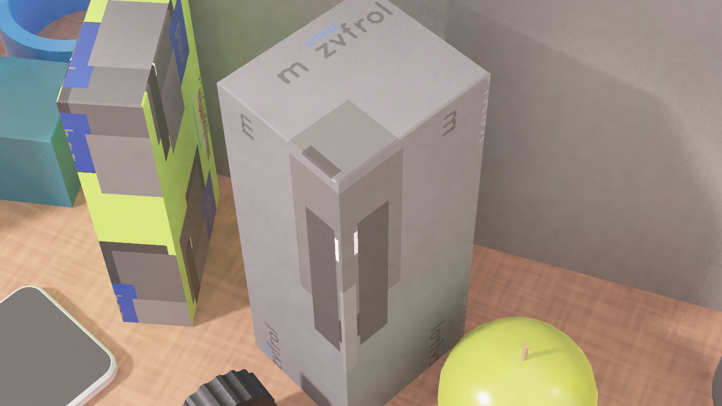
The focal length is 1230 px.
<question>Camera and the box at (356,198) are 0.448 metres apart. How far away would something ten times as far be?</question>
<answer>4.48 metres.</answer>
